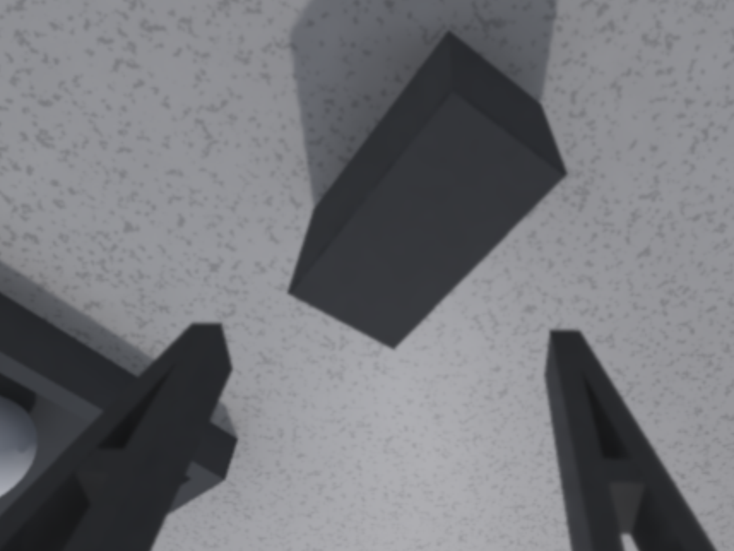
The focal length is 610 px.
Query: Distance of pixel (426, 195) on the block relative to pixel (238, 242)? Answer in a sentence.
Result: In the real scene, pixel (426, 195) on the block and pixel (238, 242) are separated by 5.9cm, point to point.
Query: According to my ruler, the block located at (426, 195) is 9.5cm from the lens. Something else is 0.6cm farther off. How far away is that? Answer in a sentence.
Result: Going by the figure you gave, it's 10.1cm.
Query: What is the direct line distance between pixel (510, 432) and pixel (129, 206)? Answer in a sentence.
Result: The vector from pixel (510, 432) to pixel (129, 206) has a length of 11.4cm.
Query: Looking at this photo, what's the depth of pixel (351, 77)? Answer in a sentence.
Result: Measured from the camera, pixel (351, 77) is 11.5cm away.
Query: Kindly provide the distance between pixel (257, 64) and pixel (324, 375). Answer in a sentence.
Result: Measured in 3D, the distance from pixel (257, 64) to pixel (324, 375) is 8.2cm.
